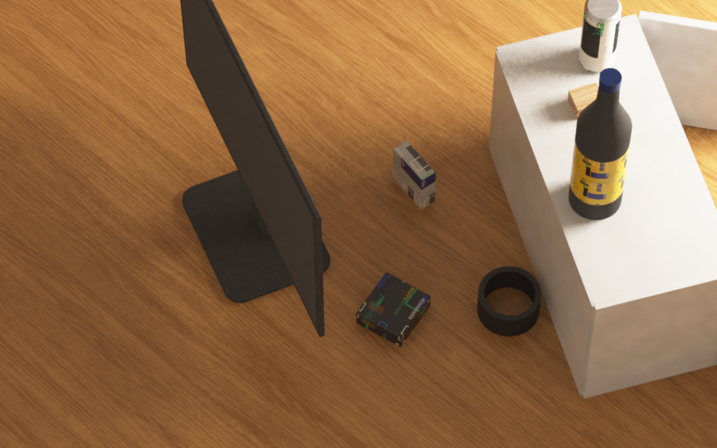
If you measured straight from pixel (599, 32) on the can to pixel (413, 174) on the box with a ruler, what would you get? 1.3ft
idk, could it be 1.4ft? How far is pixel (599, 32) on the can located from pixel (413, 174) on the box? 1.3ft
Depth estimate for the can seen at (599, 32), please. 13.1ft
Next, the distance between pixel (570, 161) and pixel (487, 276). 0.8ft
